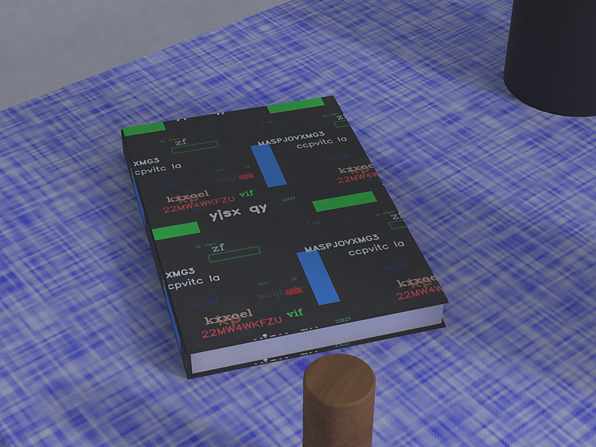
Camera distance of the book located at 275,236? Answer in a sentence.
It's about 54 centimetres away.
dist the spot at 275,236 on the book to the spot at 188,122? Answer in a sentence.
They're about 10.6 centimetres apart.
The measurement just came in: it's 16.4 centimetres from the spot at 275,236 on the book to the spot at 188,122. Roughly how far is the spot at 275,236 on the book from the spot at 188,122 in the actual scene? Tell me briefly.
Using the given value, 16.4 centimetres.
